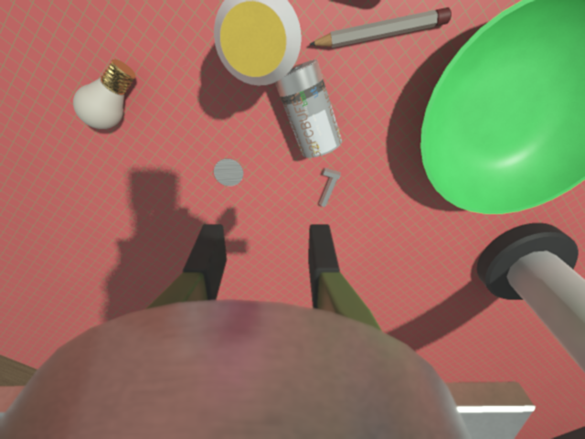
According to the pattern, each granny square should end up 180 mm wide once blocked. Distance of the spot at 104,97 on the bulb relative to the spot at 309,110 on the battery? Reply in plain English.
142 mm or so.
